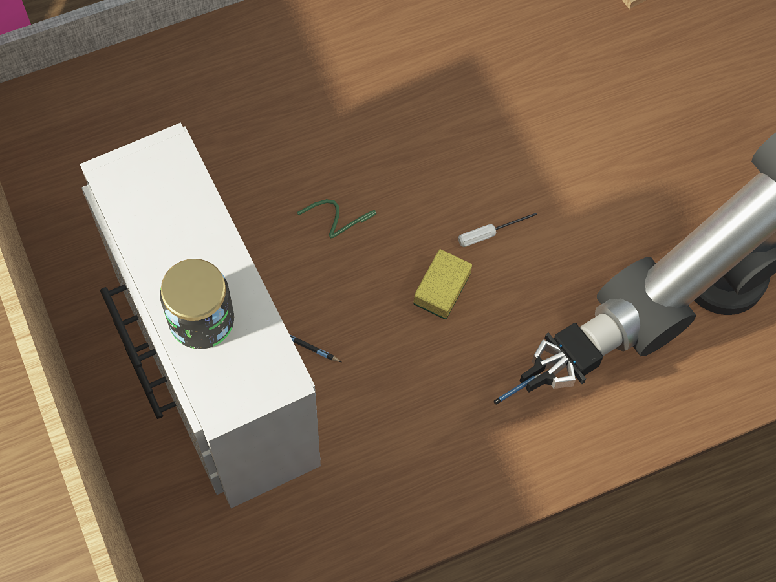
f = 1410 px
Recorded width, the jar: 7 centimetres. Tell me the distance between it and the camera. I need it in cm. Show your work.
Physical span = 7.0 cm (your figure)
Edges: (164, 314), (229, 293)
Span in the image = sqrt((229 - 164)**2 + (314 - 293)**2) = 68 px
Distance = focal length * physical span / span in the image = 1410 * 7.0 / 68 = 145.1 cm
